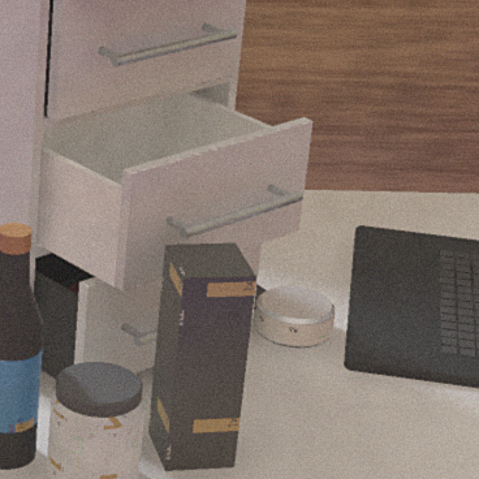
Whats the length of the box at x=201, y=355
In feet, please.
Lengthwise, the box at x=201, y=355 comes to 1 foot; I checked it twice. 1 foot
